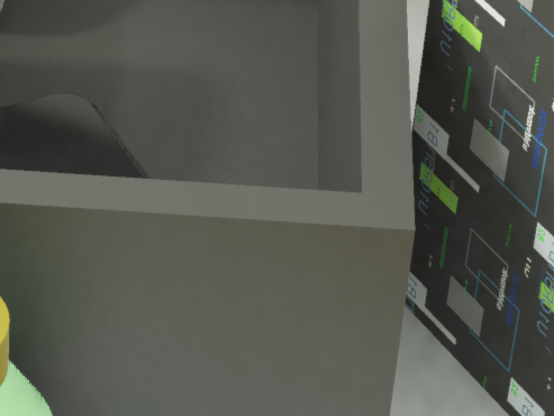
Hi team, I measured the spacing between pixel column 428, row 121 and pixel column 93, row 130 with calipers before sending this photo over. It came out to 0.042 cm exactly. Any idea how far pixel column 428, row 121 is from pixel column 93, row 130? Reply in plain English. About 11.5 cm, going by the photo. Is 0.042 cm a typo?
